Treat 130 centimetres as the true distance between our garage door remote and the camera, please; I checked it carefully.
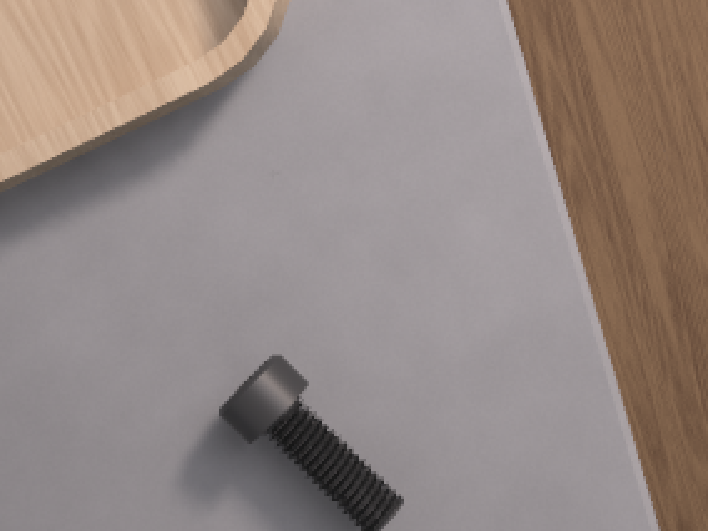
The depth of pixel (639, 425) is 111.9 centimetres.
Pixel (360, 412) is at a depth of 28.3 centimetres.
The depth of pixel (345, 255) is 28 centimetres.
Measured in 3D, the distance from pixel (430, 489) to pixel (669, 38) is 87.8 centimetres.
